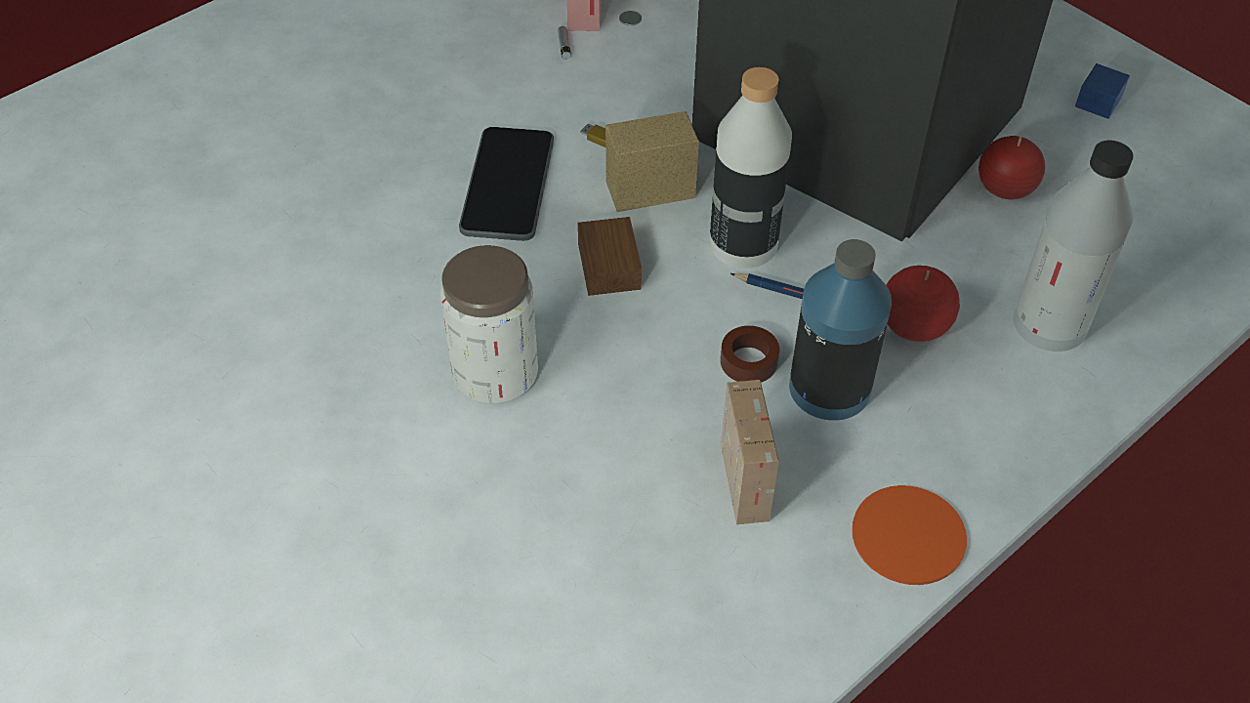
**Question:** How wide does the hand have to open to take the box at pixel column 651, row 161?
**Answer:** 8.6 cm

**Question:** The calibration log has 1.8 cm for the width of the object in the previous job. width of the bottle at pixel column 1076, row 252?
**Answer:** 6.4 cm

